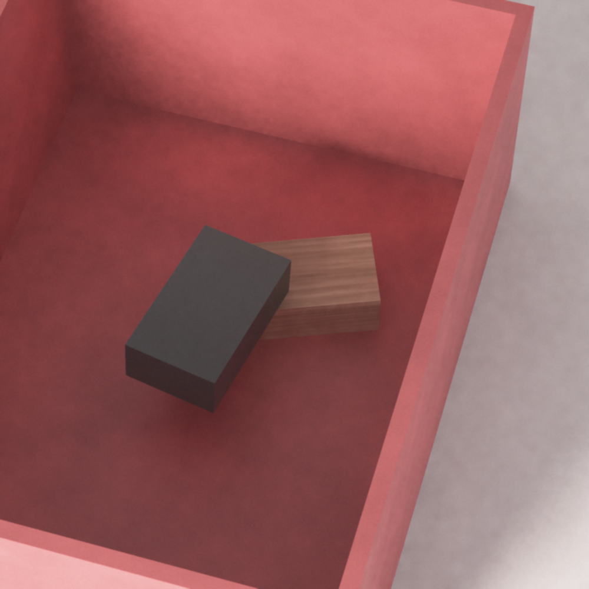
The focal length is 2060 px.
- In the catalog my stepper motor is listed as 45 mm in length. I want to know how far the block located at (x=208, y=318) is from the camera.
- 1177 mm.
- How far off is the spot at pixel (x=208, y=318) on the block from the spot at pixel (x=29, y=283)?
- 151 mm.
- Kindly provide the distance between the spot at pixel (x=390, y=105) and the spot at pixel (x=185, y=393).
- 234 mm.
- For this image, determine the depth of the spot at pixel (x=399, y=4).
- 1192 mm.
